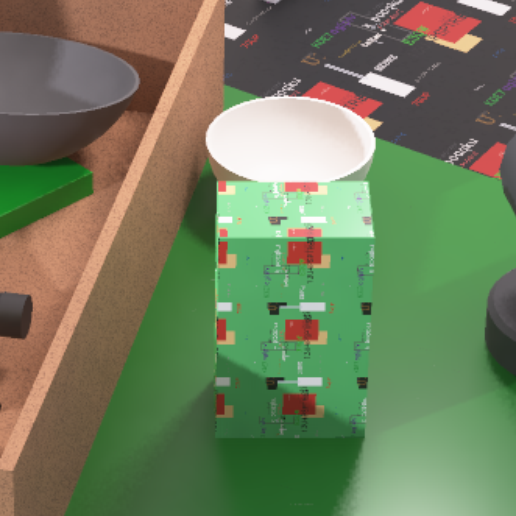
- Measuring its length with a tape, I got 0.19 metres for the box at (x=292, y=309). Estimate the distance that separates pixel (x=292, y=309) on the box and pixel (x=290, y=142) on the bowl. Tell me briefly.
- 0.38 metres
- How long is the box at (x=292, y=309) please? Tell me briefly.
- 0.19 metres.
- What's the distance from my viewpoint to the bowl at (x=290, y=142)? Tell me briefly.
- The camera is 2.3 metres from the bowl at (x=290, y=142).
